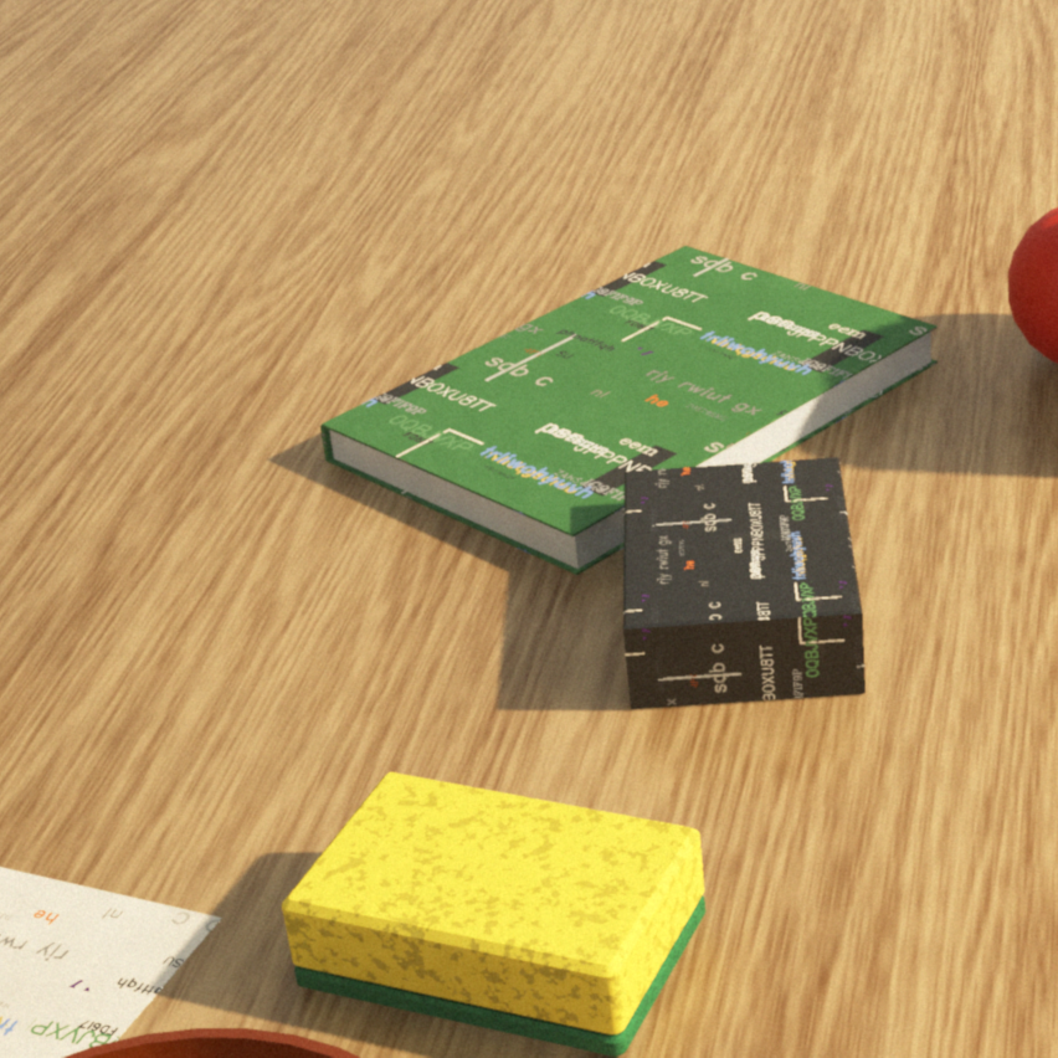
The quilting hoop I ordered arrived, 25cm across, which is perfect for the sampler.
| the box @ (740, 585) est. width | 6.8cm |
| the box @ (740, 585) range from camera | 70.6cm |
